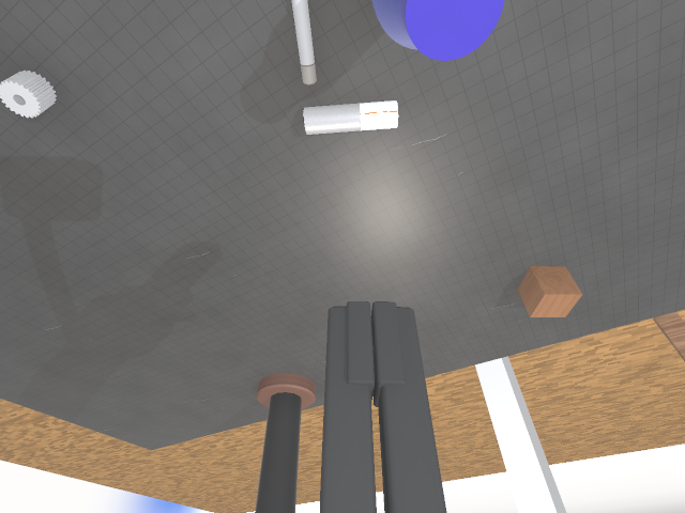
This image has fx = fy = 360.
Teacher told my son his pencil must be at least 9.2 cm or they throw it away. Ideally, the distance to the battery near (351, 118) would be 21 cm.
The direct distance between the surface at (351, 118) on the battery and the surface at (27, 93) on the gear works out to 20.9 cm.
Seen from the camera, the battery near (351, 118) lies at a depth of 25 cm.
